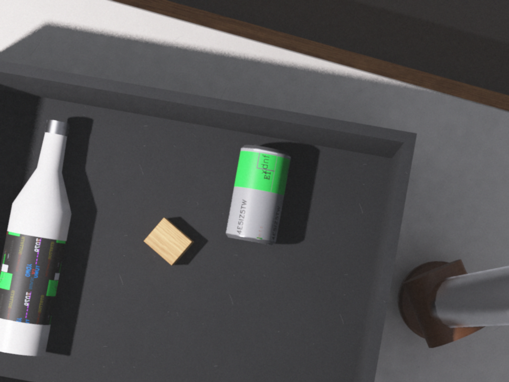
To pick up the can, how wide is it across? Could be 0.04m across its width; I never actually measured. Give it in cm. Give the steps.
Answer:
Depth ≈ 149.5 cm
Opposite edges: (233, 189), (283, 198)
Span in the image = √((283 − 233)² + (198 − 189)²) = 51 px
Focal length ≈ 1160 px
Real span = depth × span in the image / focal length = 149.5 × 51 / 1160 = 6.6 cm
